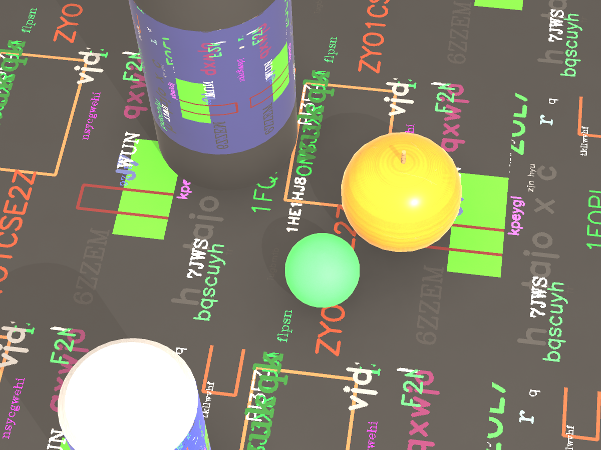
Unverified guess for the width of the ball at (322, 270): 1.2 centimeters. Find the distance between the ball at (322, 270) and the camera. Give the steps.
Physical span ≈ 4.2 cm
Edge pixels: (285, 270), (359, 270)
Span in the image = 359 − 285 = 74 px
Focal length ≈ 1390 px
Depth = focal length × physical span / span in the image = 1390 × 4.2 / 74 = 78.9 cm
